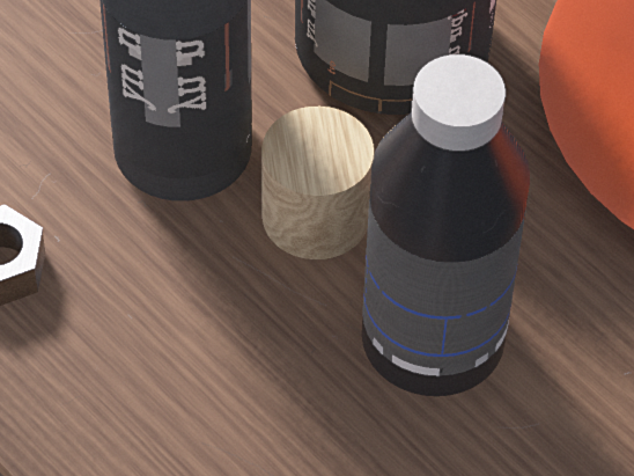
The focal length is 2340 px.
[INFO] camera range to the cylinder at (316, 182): 34.5 inches.
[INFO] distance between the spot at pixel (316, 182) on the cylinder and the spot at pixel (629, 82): 6.1 inches.
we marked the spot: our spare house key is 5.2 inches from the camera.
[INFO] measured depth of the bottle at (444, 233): 31 inches.
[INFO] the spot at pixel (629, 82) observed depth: 37.5 inches.
